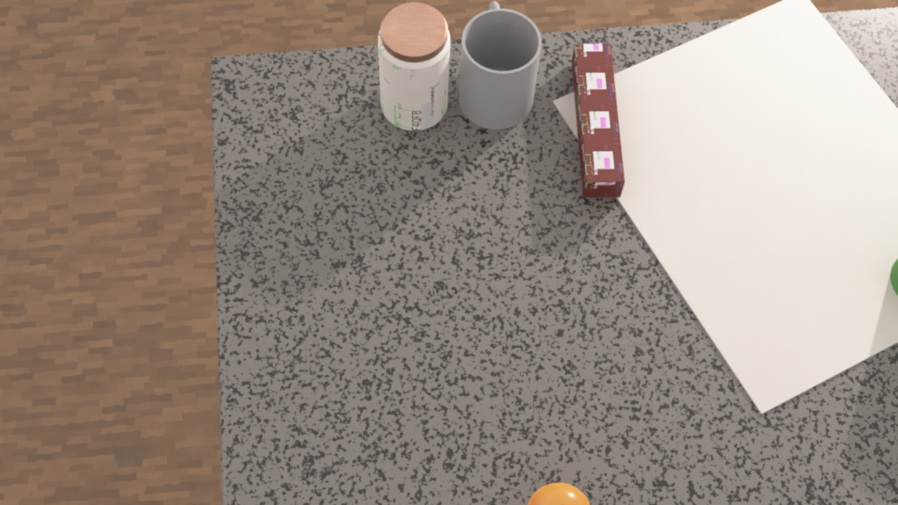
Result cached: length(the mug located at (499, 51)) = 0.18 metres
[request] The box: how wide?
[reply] About 0.06 metres
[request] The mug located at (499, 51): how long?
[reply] 0.18 metres
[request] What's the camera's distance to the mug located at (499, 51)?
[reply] About 1.93 metres
